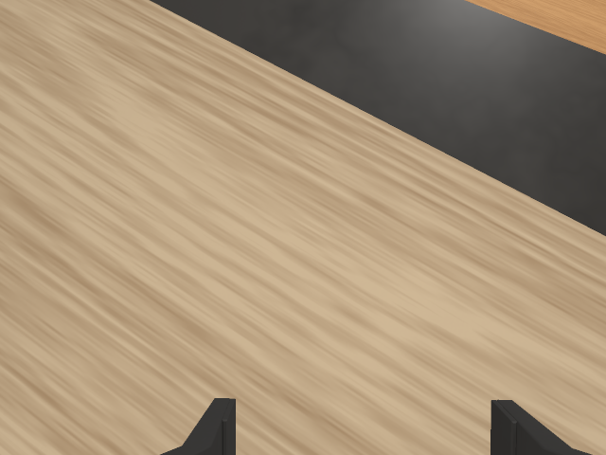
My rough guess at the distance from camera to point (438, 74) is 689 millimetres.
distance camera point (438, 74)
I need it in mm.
195

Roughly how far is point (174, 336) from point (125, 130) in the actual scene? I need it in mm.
78

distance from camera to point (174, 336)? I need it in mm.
165

